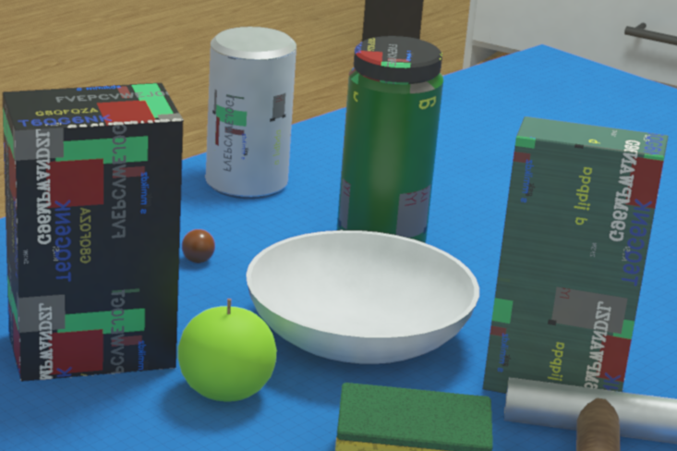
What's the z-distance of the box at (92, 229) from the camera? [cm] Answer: Approximately 102.6 cm
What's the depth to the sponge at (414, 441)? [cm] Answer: Approximately 94.4 cm
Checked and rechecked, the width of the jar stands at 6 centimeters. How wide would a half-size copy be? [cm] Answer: 3 cm
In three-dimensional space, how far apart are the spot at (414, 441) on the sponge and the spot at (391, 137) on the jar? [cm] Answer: Approximately 28.1 cm
